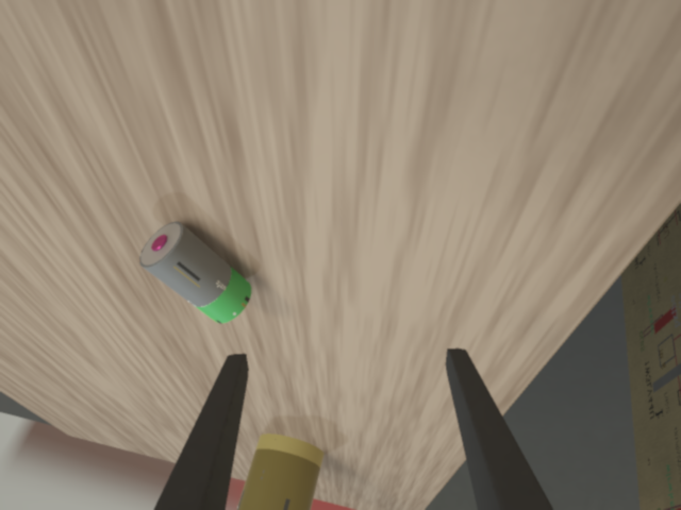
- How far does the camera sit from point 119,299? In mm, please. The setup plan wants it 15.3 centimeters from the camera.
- 332 mm or so.
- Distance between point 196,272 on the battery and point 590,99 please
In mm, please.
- I get 170 mm.
